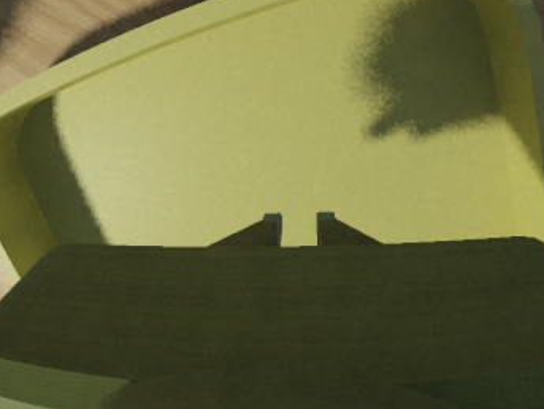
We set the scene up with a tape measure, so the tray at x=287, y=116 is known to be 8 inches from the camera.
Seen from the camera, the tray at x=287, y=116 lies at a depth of 8 inches.
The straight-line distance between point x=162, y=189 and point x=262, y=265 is 6 inches.
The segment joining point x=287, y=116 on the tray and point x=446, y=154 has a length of 3 inches.
